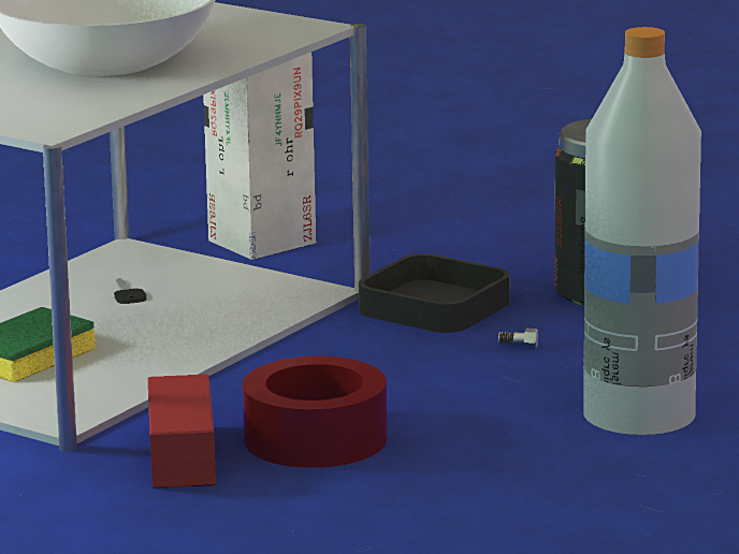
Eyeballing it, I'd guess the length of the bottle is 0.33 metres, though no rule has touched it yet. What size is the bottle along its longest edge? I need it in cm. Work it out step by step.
Depth ~ 235.4 cm
Endpoints: (640, 434), (644, 27)
Apparent span = sqrt((644 - 640)**2 + (434 - 27)**2) = 407 px
Focal length ~ 3080 px
Real span = depth * apparent span / focal length = 235.4 * 407 / 3080 = 31.1 cm
